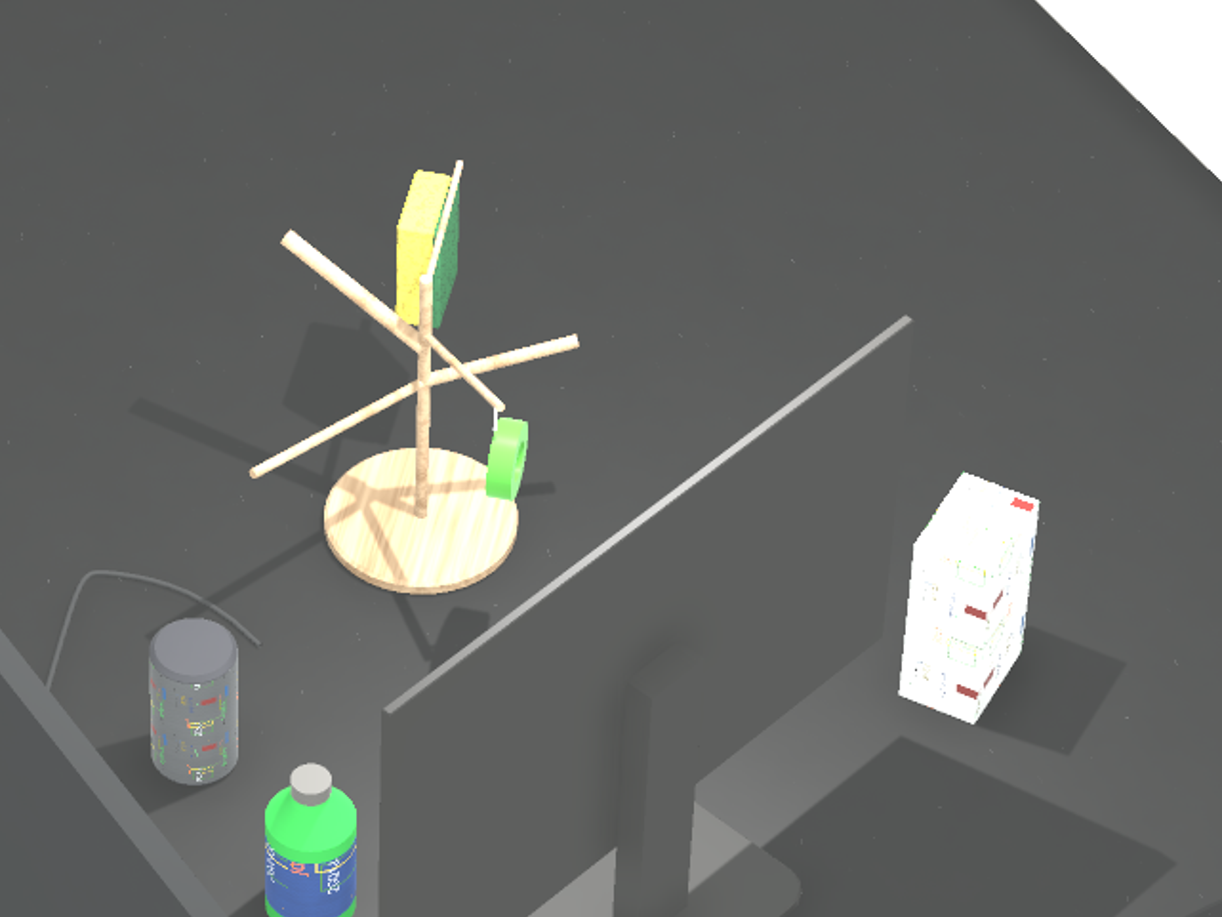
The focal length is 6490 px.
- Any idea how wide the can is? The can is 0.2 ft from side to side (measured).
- 0.2 ft.
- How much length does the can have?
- 0.4 ft.
